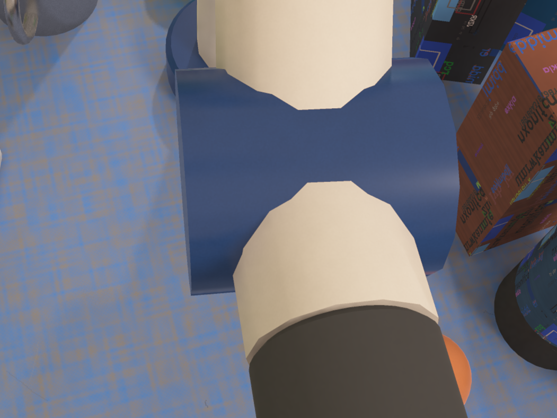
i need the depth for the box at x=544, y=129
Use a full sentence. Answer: The camera is separated from the box at x=544, y=129 by 43 cm.
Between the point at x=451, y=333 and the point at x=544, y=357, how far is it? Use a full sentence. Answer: A string stretched from the point at x=544, y=357 to the point at x=451, y=333 would measure 5.9 cm.
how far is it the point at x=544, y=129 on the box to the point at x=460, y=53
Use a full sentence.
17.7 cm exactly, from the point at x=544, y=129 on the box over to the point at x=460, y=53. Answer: The direct distance between the point at x=544, y=129 on the box and the point at x=460, y=53 works out to 17.7 cm.
